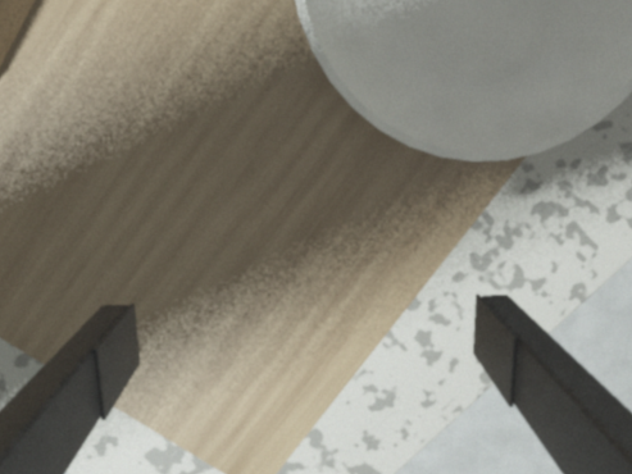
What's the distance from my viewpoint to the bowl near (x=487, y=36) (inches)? 8.7 inches
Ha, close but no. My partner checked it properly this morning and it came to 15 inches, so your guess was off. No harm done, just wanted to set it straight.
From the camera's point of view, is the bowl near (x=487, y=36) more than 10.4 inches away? Yes
